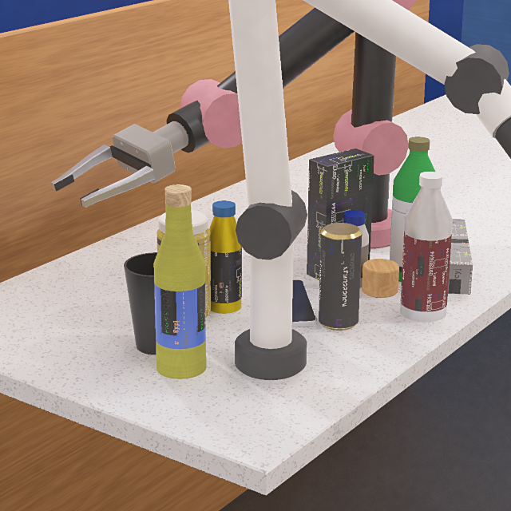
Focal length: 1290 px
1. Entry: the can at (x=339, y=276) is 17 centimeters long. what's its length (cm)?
17 centimeters
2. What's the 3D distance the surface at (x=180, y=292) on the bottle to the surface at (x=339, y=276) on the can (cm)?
approximately 29 centimeters
